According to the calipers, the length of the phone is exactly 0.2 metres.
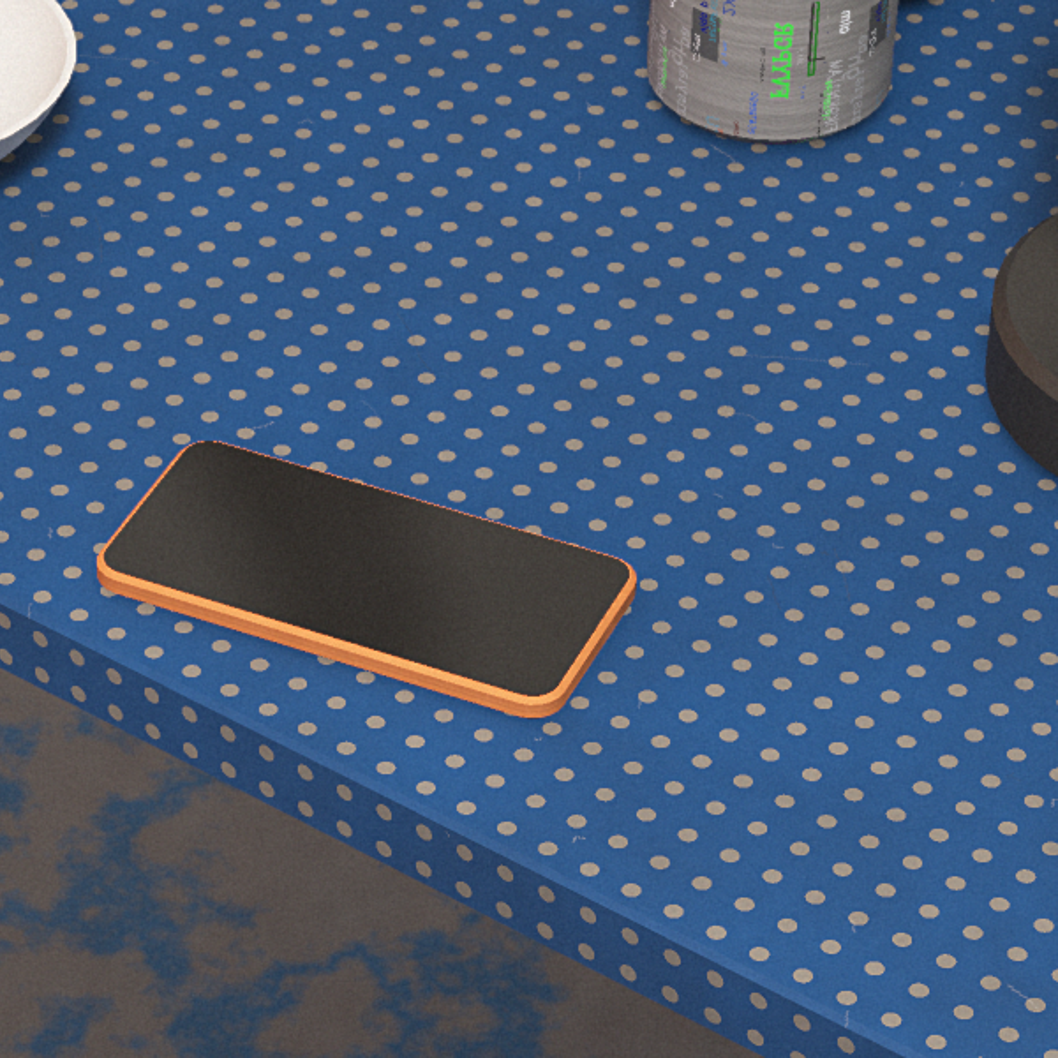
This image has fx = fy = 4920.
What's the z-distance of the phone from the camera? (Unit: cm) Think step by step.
Physical size = 20.0 cm (from the question)
Opposite edges: (133, 510), (602, 647)
Apparent size = √((602 - 133)² + (647 - 510)²) = 489 px
Distance = focal length · physical size / apparent size = 4920 · 20.0 / 489 = 201.2 cm
